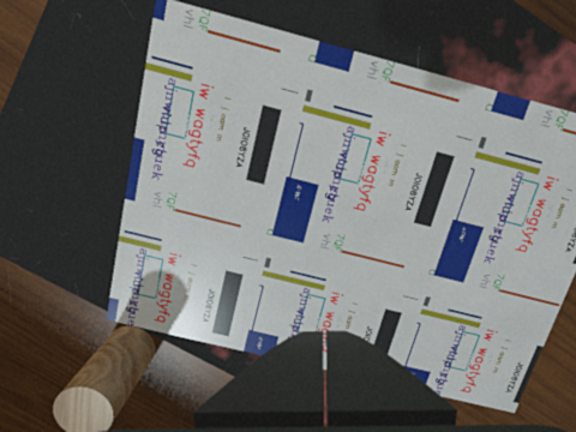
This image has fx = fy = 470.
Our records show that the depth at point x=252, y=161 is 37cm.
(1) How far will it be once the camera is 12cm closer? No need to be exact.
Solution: 25cm
